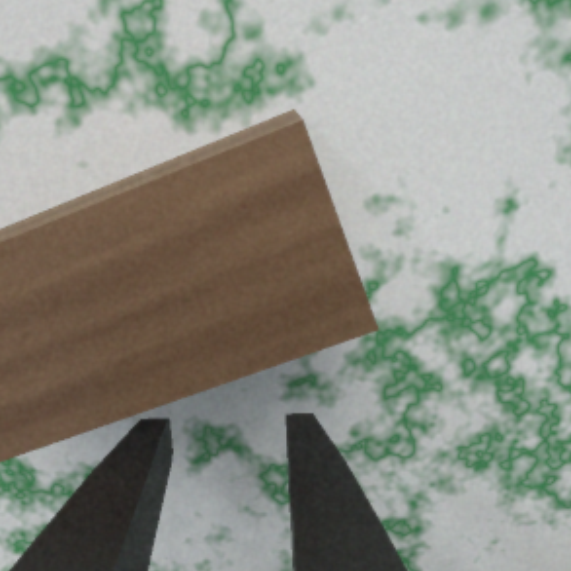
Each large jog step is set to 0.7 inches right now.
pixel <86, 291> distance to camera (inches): 3.7
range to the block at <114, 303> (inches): 3.7
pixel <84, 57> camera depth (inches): 5.2
